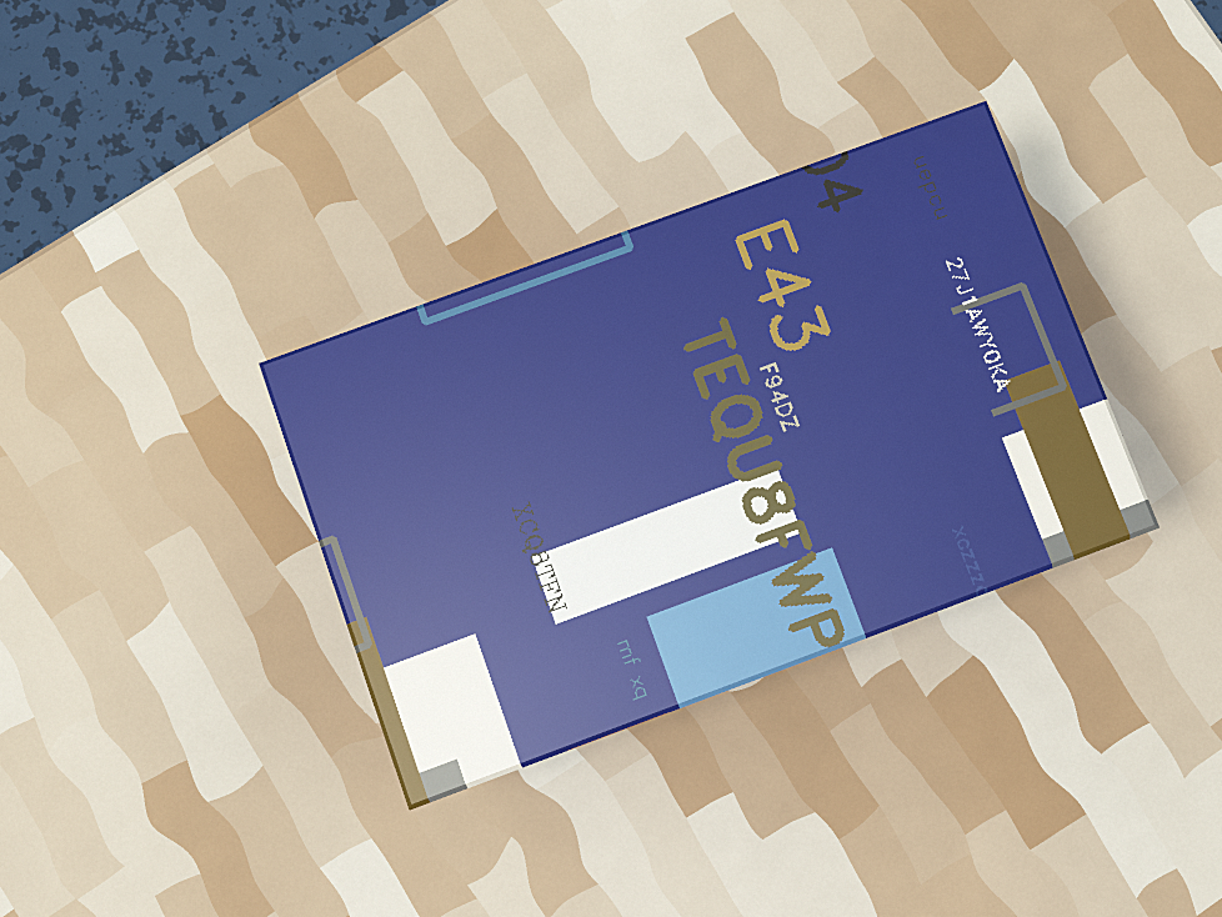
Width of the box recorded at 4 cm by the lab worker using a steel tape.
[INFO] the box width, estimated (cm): 4
